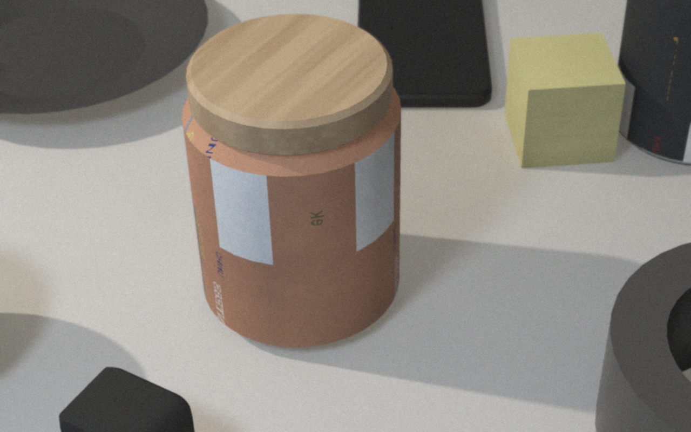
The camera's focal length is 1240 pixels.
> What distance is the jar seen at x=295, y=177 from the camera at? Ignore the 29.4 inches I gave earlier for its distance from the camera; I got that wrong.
around 17.1 inches
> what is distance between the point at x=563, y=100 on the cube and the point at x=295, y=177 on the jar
around 6.9 inches
